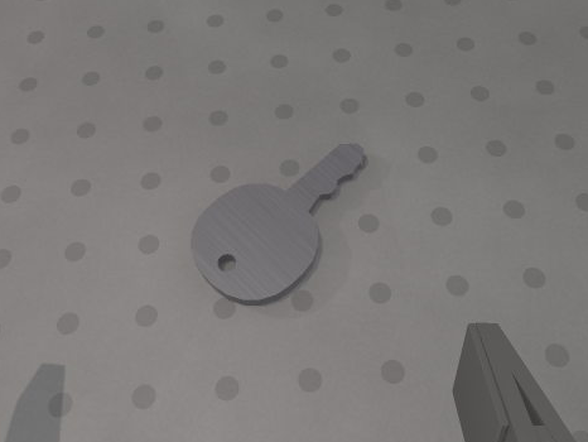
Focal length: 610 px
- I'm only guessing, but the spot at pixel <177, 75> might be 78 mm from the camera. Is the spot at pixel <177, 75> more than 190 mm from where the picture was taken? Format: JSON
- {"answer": false}
